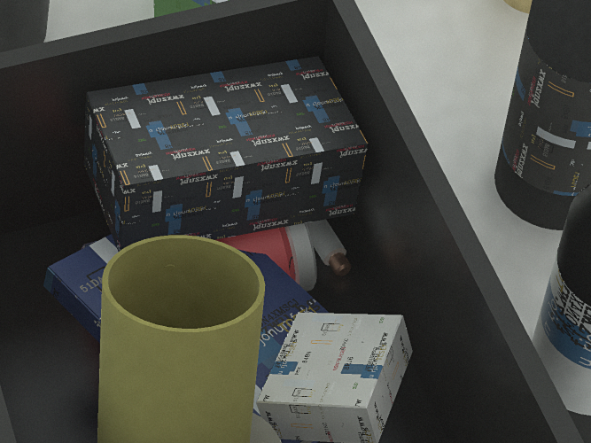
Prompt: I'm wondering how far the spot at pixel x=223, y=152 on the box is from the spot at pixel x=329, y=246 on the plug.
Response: 14.4 cm

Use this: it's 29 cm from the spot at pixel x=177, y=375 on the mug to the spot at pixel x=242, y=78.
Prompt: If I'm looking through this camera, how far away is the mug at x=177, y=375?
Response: 85 cm

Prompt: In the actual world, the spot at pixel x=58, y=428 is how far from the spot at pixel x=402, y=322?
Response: 24.3 cm

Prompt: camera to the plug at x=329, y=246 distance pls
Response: 114.1 cm

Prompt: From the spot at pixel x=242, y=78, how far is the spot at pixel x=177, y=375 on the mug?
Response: 29 cm

